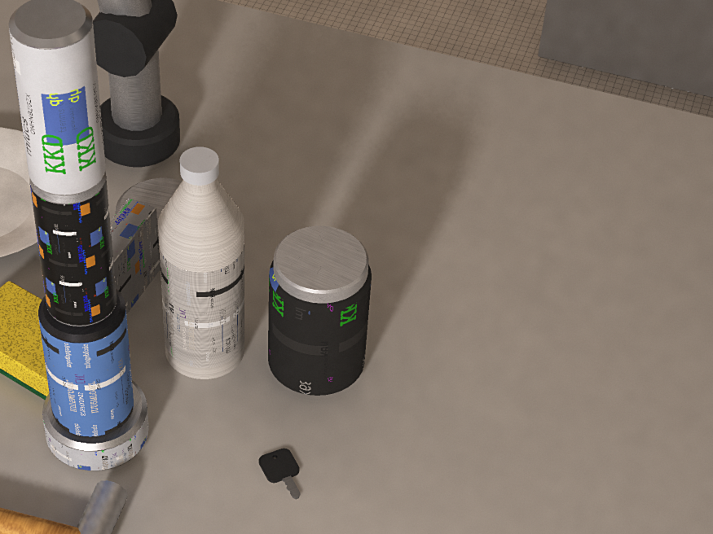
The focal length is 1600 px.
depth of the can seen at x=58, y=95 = 102.6 centimetres
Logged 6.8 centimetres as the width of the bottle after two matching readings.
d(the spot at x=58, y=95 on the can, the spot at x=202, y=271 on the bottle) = 28 centimetres
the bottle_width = 6.8 centimetres
